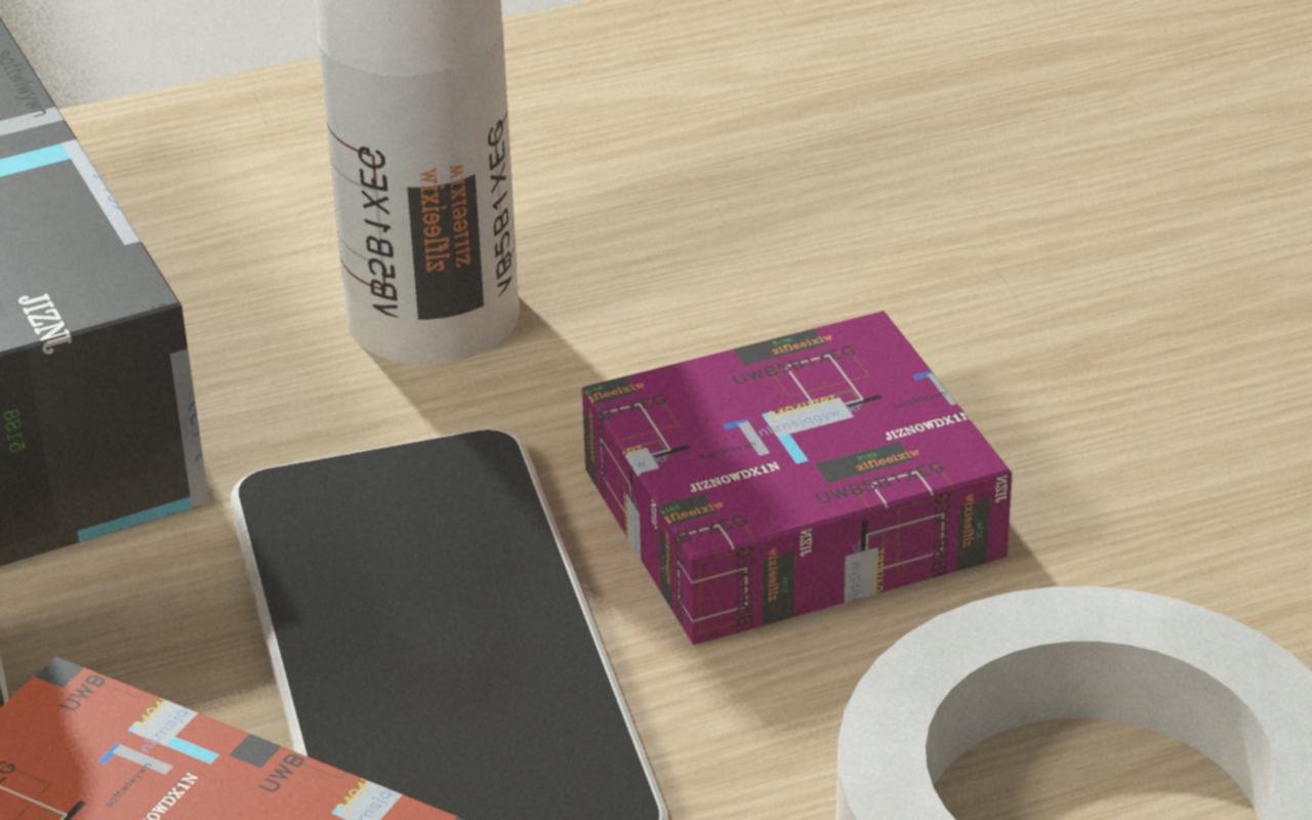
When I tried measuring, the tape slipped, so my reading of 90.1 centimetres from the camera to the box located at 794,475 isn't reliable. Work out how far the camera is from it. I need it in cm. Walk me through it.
Physical size ≈ 9.1 cm
Edges: (617, 521), (971, 422)
Size in pixels = √((971 − 617)² + (521 − 422)²) = 368 px
Focal length ≈ 3150 px
Depth = focal length × physical size ÷ size in pixels = 3150 × 9.1 ÷ 368 = 77.9 cm
